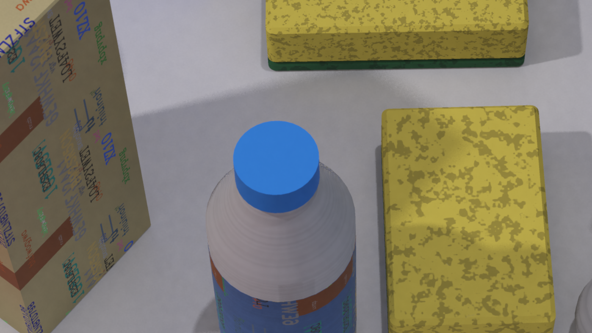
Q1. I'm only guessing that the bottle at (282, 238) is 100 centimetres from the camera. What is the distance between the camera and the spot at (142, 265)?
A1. Relative to the camera, the spot at (142, 265) sits at a depth of 86.6 centimetres.

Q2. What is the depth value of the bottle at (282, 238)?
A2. The distance between the lens and the bottle at (282, 238) is 73.9 centimetres.

